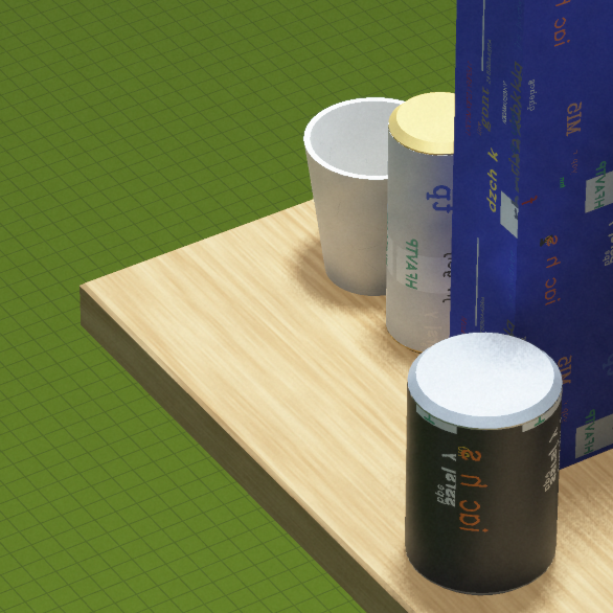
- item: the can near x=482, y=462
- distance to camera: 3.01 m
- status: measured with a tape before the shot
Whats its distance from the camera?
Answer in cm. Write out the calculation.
Depth = 301.0 cm (your figure)
No estimate is needed, so the answer is 301.0 cm.
